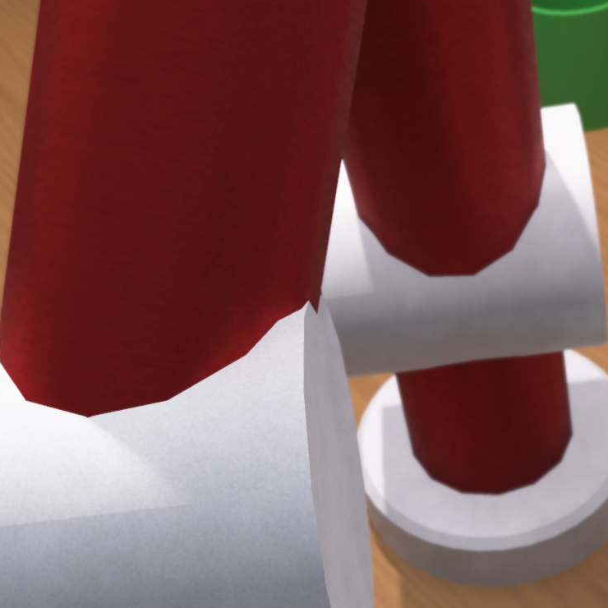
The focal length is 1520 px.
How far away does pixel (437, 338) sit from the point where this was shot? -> 577 millimetres
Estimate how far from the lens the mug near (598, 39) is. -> 830 millimetres
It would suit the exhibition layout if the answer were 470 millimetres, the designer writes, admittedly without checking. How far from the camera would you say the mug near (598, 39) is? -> 830 millimetres
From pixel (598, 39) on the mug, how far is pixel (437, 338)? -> 319 millimetres
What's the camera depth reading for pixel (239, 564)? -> 315 millimetres
